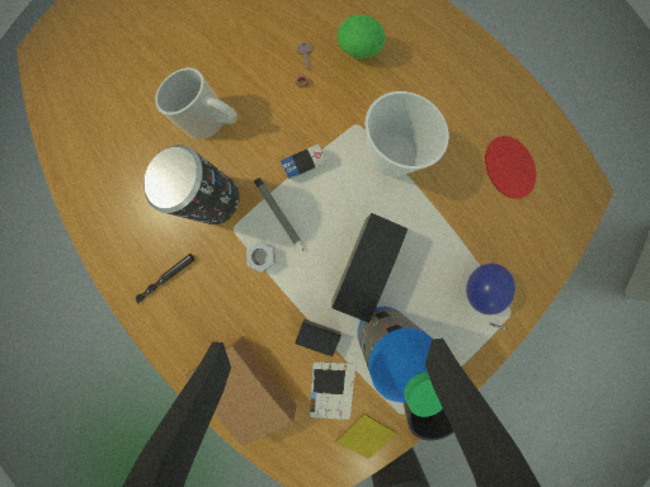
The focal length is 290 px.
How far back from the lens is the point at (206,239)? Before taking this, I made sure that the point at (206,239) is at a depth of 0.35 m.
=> 0.35 m.
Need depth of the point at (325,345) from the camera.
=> 0.324 m.
